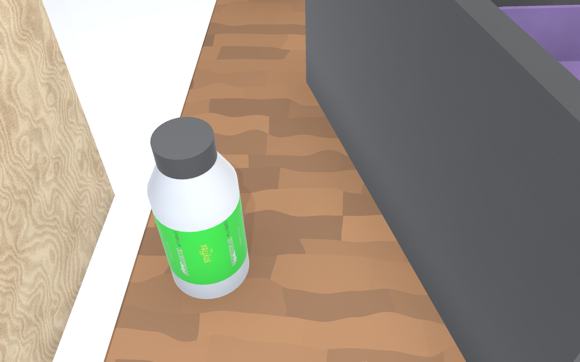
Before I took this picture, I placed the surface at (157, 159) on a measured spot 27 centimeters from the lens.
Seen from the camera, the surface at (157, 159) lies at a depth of 27 centimeters.
